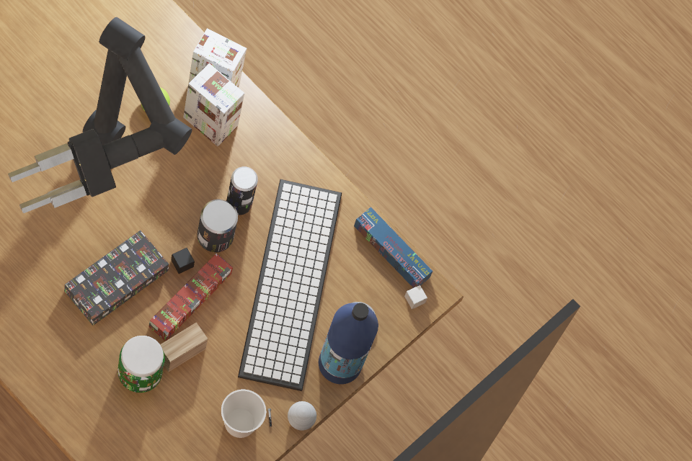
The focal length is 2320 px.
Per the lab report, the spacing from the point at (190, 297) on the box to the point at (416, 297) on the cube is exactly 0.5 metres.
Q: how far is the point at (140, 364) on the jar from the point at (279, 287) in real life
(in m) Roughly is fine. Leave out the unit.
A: 0.4
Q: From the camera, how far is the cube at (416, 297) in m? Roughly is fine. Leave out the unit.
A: 5.1
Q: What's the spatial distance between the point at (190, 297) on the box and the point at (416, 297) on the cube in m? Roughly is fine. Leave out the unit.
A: 0.5
